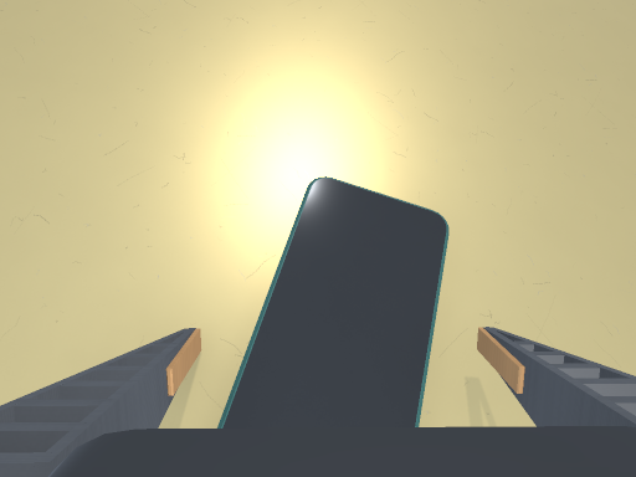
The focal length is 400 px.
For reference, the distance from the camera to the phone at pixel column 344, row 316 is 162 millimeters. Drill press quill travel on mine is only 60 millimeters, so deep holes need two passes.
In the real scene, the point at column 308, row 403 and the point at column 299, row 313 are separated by 33 millimeters, point to point.
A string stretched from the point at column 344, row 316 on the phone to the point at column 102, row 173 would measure 129 millimeters.
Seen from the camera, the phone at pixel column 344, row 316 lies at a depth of 162 millimeters.
